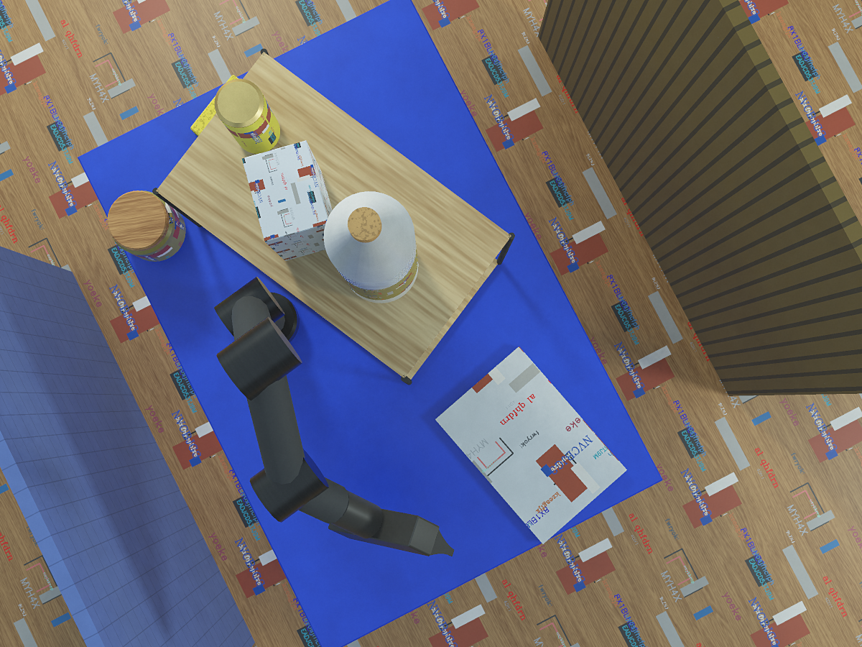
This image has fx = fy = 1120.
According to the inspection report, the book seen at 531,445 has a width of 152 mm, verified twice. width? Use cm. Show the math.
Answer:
Actual span = 15.2 cm (from the question)
So the width is 15.2 cm.
